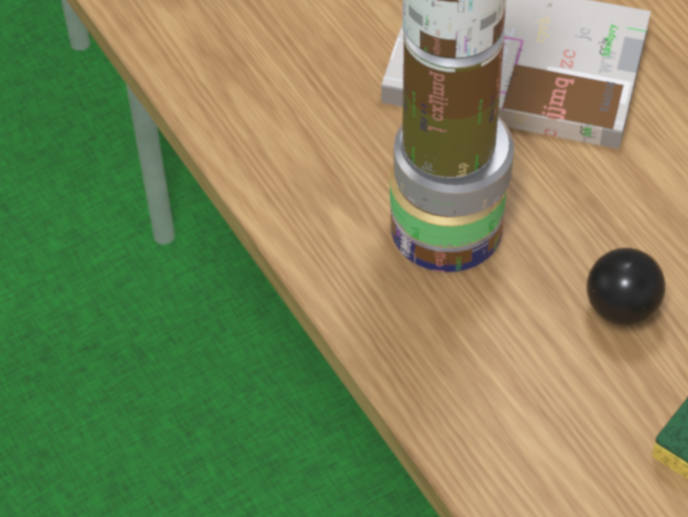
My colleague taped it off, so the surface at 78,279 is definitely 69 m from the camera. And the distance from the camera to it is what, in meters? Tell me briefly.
That 69 m doesn't fit this picture. I'd estimate 2.37 m.

